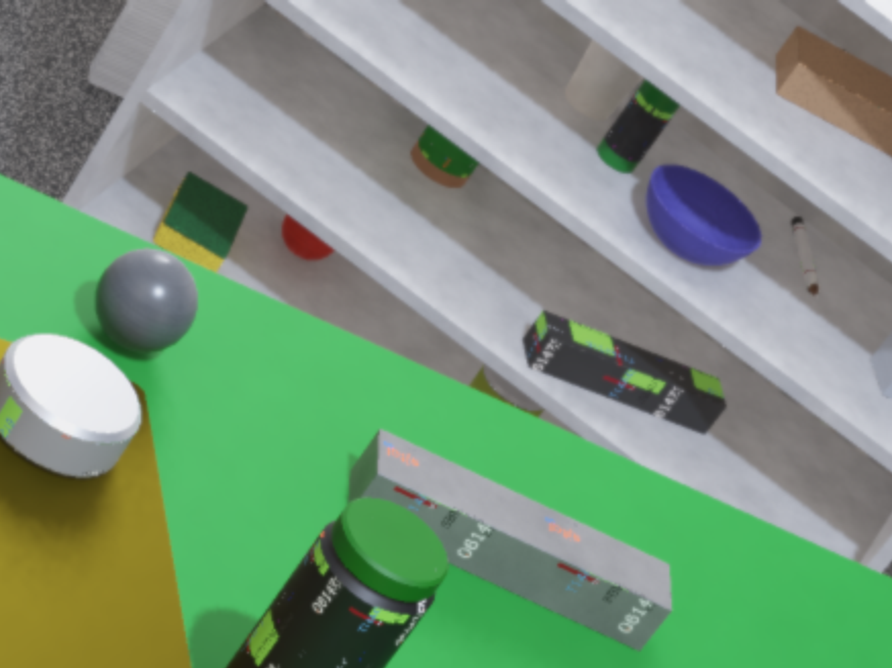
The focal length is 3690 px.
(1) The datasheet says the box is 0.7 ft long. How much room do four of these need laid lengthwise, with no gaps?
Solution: 2.8 ft
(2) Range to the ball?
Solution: approximately 7.3 ft
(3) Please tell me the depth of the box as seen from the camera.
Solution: approximately 7.4 ft
